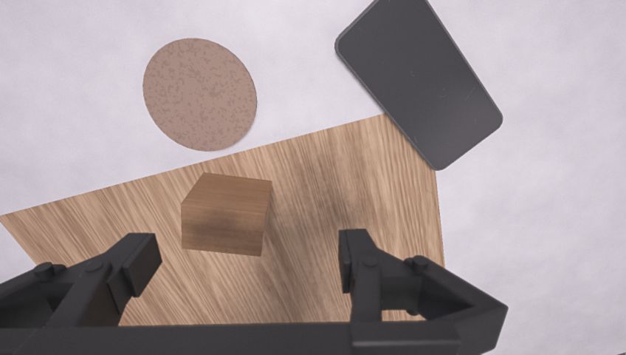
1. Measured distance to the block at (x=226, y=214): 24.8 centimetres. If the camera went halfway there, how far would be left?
12.4 centimetres
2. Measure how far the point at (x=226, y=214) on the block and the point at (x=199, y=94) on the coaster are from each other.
About 10.6 centimetres
